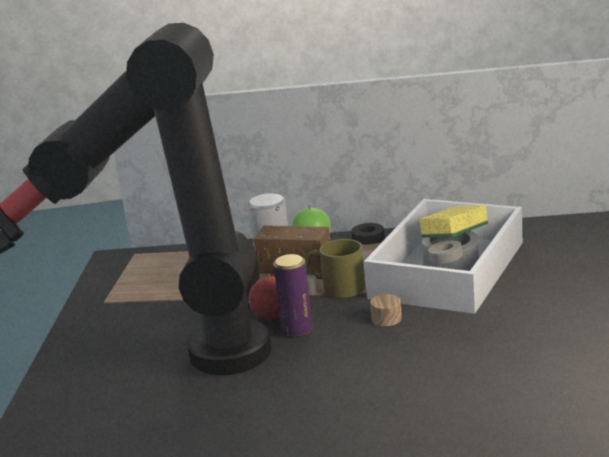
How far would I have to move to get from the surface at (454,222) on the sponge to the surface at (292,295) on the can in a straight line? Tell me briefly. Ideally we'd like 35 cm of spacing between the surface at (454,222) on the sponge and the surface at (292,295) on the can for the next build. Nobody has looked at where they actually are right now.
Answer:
About 36 cm, straight-line.
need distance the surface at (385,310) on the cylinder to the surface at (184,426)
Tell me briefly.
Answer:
Approximately 40 cm.
